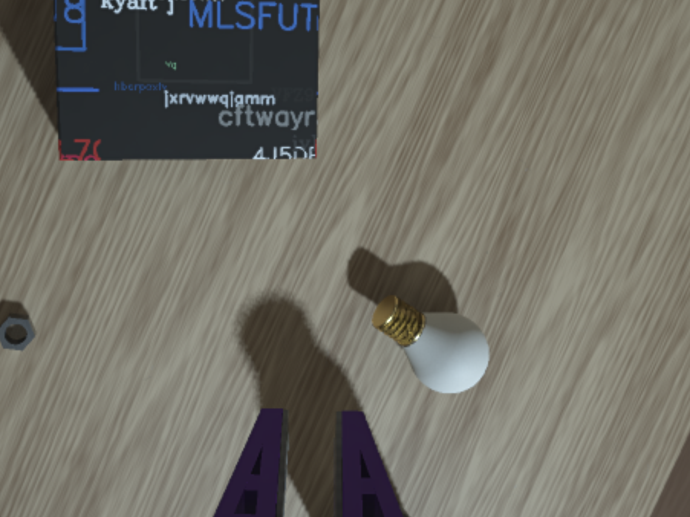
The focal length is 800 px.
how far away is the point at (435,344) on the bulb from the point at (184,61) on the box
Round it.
16 centimetres.
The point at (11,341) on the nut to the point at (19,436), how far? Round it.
4 centimetres.
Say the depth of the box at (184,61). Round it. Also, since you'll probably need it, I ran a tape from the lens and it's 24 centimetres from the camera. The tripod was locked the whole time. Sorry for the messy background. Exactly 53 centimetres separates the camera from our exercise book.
24 centimetres.
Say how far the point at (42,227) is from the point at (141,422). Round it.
9 centimetres.
